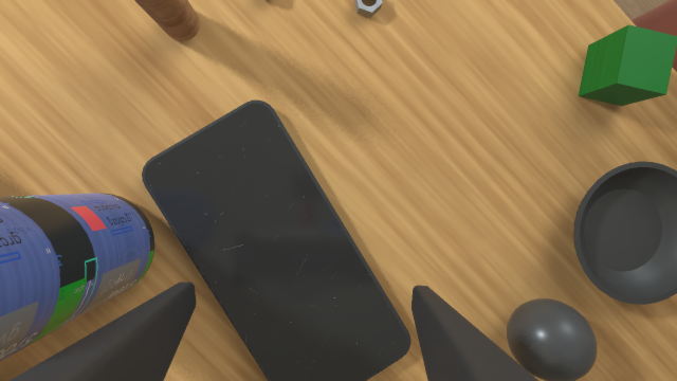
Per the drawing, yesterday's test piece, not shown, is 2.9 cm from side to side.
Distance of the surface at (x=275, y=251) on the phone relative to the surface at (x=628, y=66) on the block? They're about 19.9 cm apart.
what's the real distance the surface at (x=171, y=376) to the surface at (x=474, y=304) Roughly 16.8 cm.
